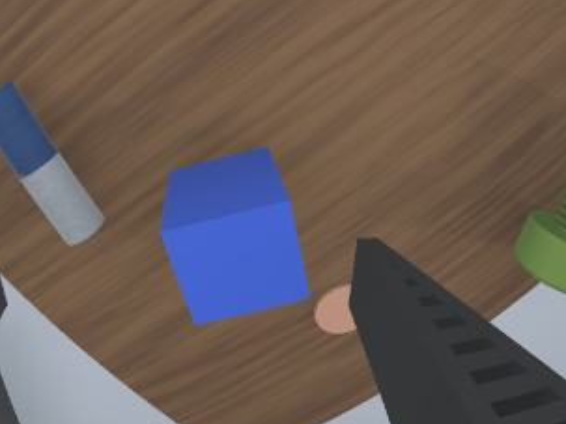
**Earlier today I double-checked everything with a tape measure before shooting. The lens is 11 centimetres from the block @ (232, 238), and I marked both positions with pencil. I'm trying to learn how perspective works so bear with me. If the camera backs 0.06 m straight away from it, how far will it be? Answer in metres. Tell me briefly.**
It works out to 0.17 m.

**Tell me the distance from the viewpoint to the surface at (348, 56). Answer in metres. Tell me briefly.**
Measured from the camera, the surface at (348, 56) is 0.133 m away.

